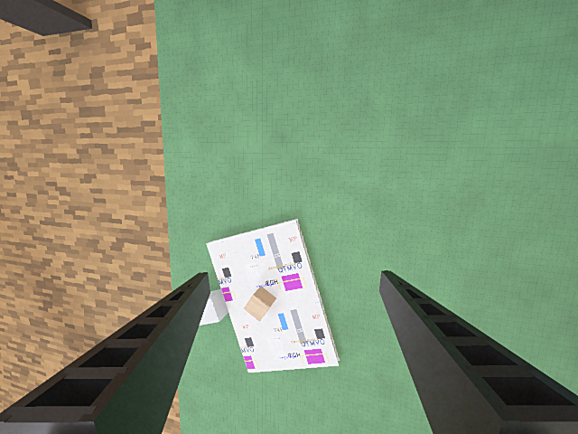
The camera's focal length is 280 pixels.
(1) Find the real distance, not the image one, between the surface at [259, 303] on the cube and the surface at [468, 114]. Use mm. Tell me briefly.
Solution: 387 millimeters
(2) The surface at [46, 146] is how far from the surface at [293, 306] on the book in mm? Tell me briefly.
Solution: Straight line: 1660 millimeters.
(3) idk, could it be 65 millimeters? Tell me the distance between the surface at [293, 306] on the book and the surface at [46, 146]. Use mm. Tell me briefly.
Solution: 1660 millimeters
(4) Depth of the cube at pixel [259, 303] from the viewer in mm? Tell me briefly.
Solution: I'd estimate 437 millimeters.
